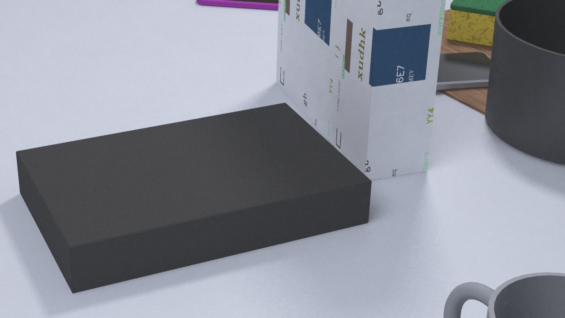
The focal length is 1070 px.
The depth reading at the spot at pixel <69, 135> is 91 cm.
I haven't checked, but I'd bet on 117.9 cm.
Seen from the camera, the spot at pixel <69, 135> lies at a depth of 91 cm.
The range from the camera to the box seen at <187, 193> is 75.6 cm.
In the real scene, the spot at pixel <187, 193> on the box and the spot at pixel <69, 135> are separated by 19.7 cm, point to point.
